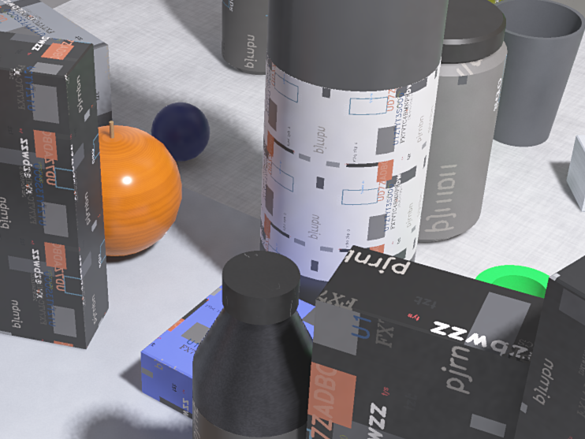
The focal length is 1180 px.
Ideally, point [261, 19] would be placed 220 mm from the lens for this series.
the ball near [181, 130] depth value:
773 mm
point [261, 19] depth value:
874 mm
